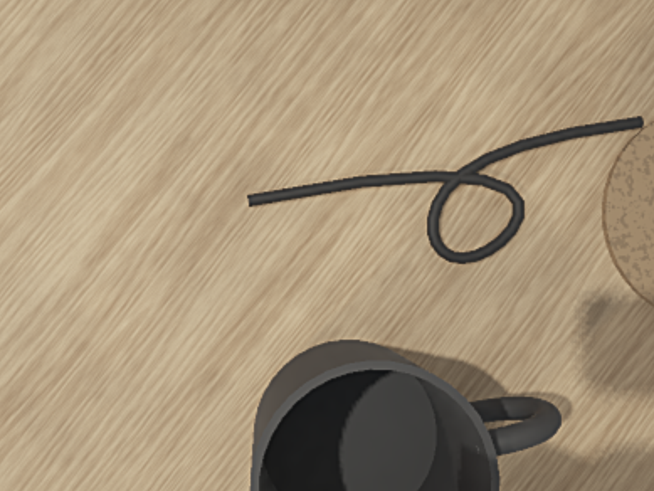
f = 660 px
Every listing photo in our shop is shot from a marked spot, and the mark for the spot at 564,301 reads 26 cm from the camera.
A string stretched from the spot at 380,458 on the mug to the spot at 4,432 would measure 14 cm.
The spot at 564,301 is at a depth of 26 cm.
